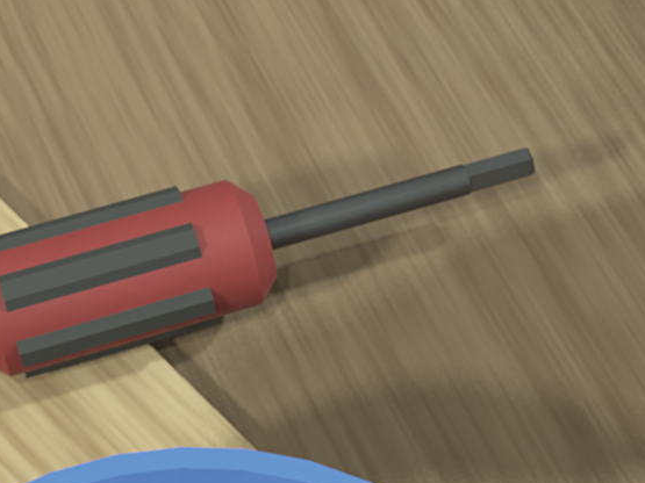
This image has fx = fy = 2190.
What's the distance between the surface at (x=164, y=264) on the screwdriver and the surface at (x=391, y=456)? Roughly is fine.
approx. 4 centimetres
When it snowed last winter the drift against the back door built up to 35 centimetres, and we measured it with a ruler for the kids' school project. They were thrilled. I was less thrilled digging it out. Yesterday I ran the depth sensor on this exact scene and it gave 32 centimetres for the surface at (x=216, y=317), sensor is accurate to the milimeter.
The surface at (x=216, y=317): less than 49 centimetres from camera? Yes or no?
yes
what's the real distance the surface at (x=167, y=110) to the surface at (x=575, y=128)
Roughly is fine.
approx. 6 centimetres
